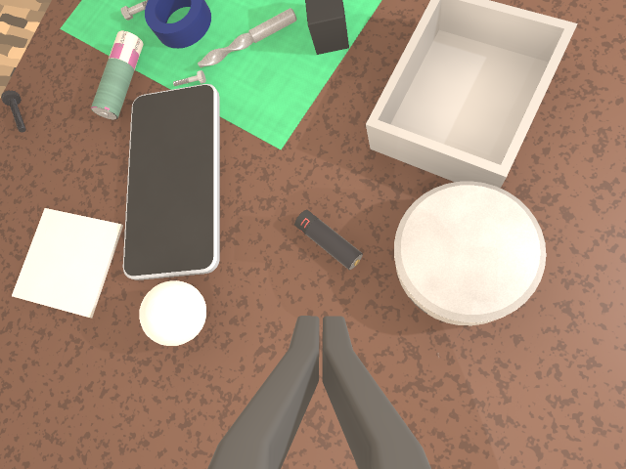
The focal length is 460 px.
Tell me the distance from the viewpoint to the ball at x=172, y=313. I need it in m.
0.286 m
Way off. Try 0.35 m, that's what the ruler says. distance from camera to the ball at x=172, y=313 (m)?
0.35 m
